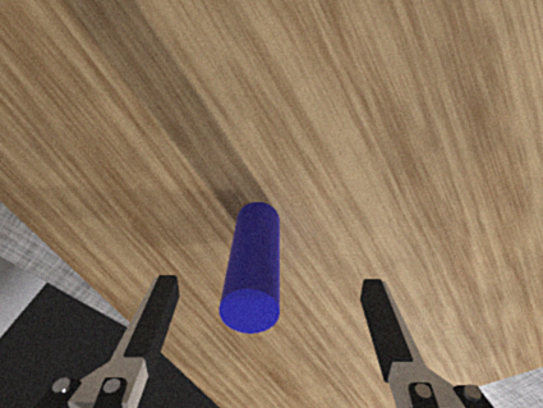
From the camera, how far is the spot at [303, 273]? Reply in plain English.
The distance between the lens and the spot at [303, 273] is 27.4 cm.
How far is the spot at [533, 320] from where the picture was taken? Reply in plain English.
Seen from the camera, the spot at [533, 320] lies at a depth of 29.4 cm.
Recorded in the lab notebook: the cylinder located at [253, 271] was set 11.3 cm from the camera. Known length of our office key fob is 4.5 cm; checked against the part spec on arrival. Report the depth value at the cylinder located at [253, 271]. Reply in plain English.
The camera sees the cylinder located at [253, 271] at a depth of 11.3 cm.
